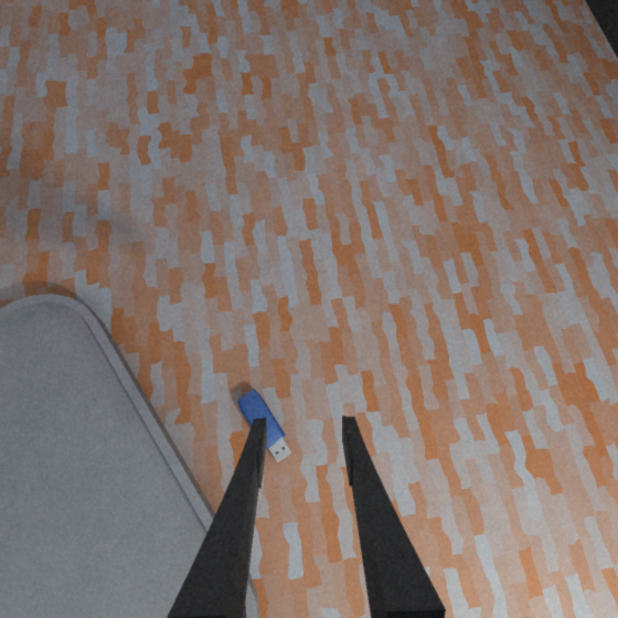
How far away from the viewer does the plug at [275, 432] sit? 10.6 in
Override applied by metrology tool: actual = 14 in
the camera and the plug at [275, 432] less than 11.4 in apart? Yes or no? no
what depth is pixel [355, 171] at 18.4 in
